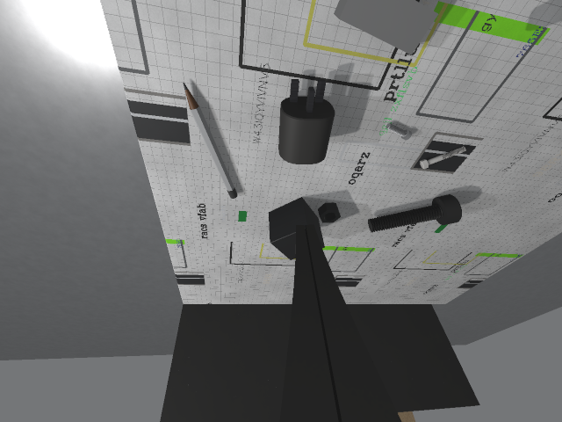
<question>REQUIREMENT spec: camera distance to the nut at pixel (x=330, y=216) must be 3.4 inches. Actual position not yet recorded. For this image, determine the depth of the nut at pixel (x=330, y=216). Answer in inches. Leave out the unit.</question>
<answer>13.3</answer>
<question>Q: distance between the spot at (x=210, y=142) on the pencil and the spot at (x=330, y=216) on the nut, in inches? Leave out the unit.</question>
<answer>7.2</answer>
